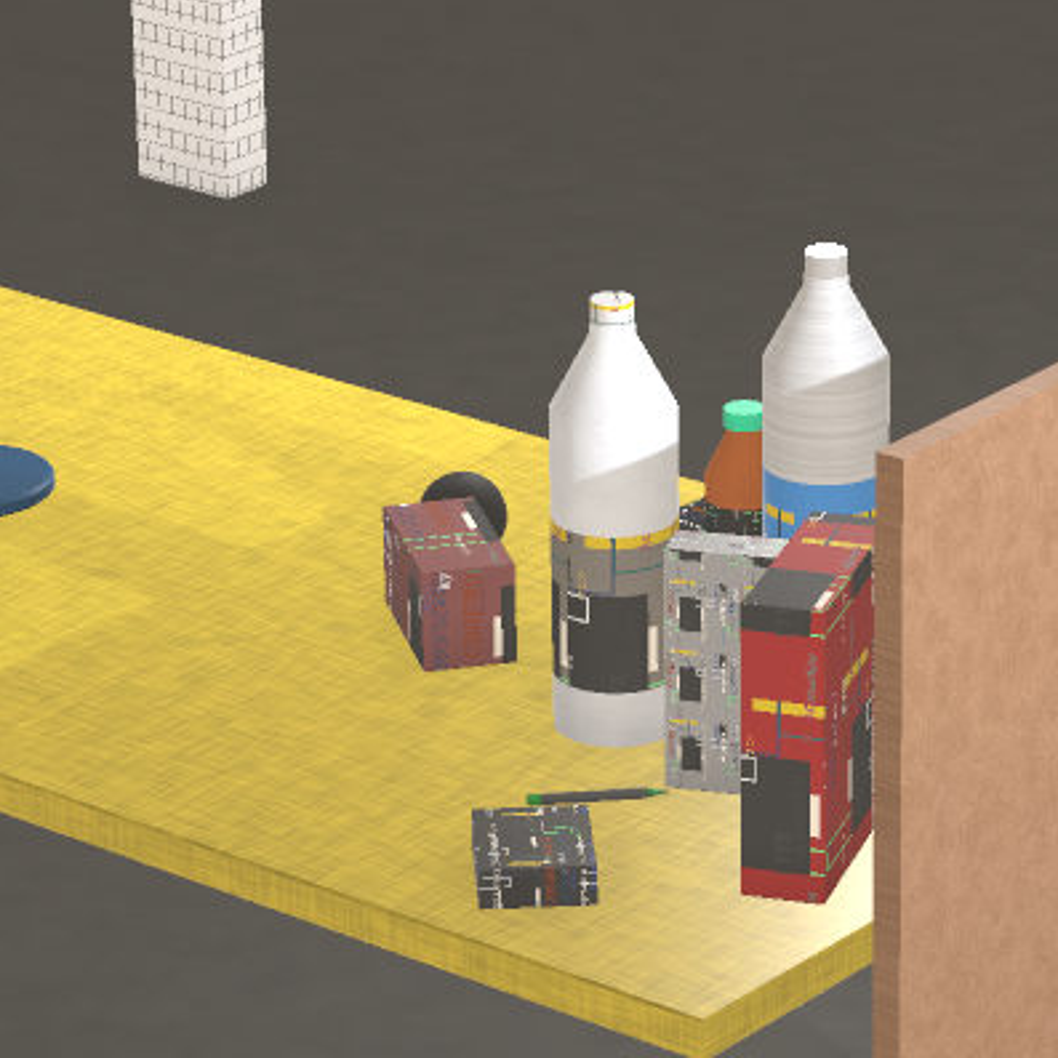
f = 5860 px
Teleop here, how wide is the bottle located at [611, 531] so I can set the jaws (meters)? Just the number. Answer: 0.09
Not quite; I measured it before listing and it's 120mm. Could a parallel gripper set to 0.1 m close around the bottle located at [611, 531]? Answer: No
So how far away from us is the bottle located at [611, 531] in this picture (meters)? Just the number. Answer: 5.47
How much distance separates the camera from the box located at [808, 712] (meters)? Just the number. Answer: 5.16
